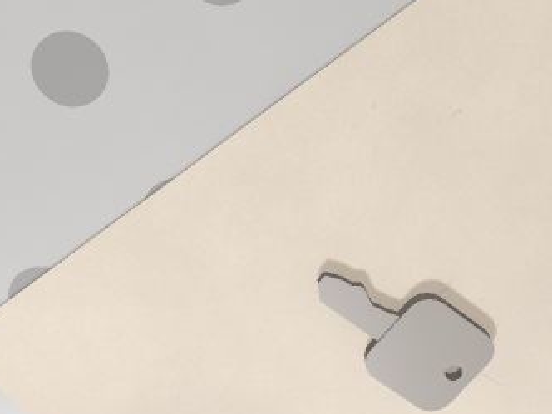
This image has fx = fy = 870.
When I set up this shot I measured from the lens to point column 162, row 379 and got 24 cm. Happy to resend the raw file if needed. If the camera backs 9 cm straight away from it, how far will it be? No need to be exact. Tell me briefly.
That would be 33 cm.

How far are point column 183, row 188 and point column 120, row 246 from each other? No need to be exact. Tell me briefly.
The 3D distance between point column 183, row 188 and point column 120, row 246 comes to 2 cm.

